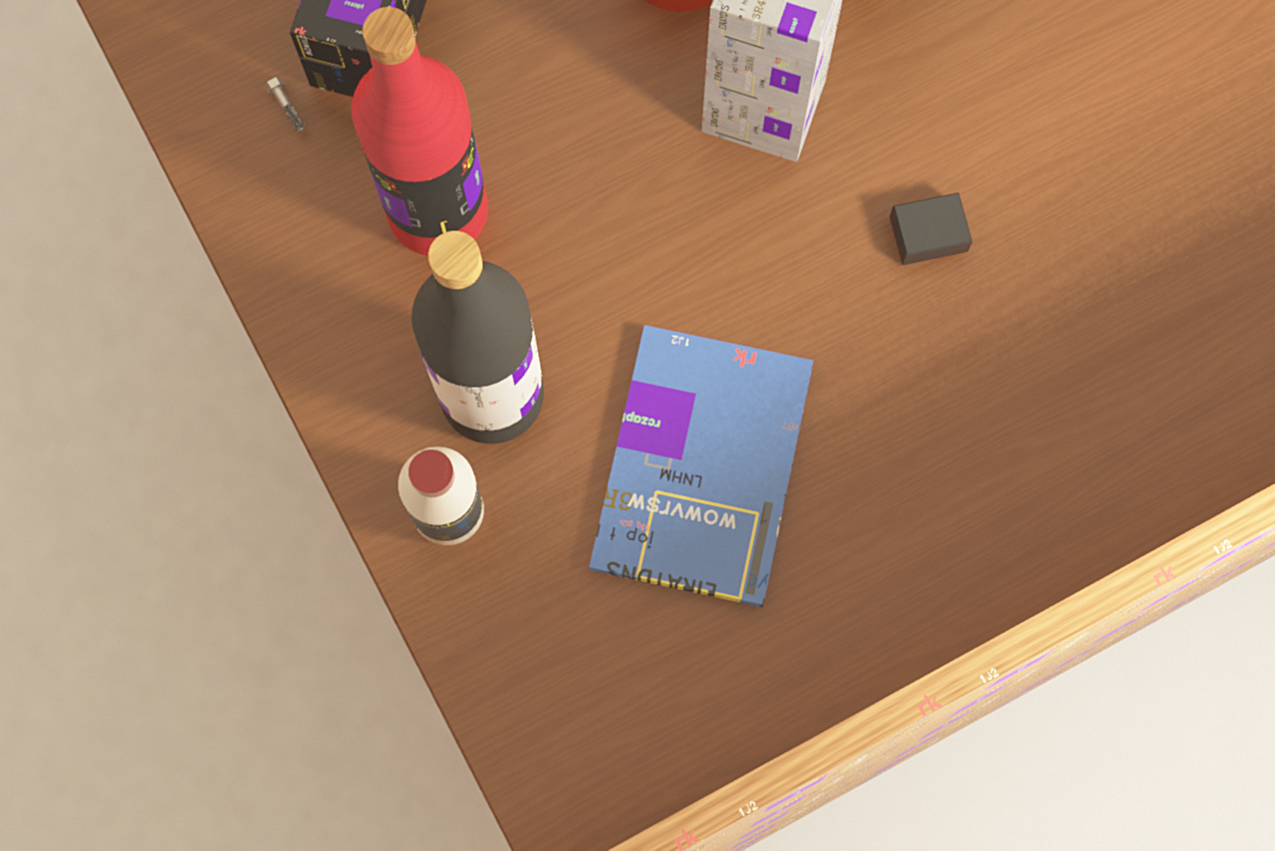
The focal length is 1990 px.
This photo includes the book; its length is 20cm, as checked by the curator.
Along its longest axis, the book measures 20cm.
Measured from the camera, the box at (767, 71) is 148cm away.
